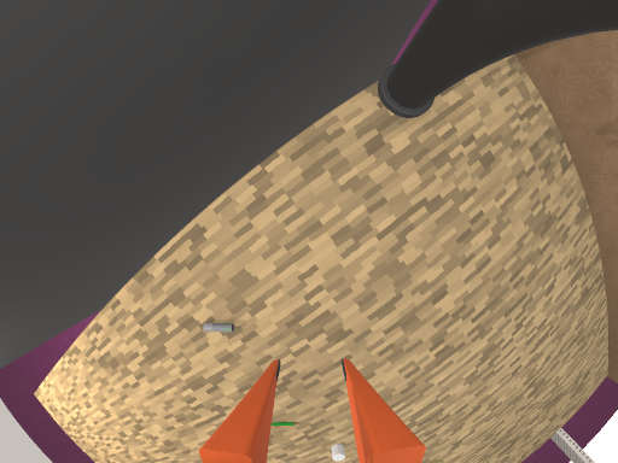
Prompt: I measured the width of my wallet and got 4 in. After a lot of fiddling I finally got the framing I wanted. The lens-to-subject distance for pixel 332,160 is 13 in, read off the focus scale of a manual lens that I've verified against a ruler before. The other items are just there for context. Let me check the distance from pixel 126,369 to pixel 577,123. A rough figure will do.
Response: ~35 in.

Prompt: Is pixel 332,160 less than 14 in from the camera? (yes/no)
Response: Yes.

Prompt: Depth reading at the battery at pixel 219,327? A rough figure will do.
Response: ~14 in.

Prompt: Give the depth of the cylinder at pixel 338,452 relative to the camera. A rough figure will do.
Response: ~14 in.

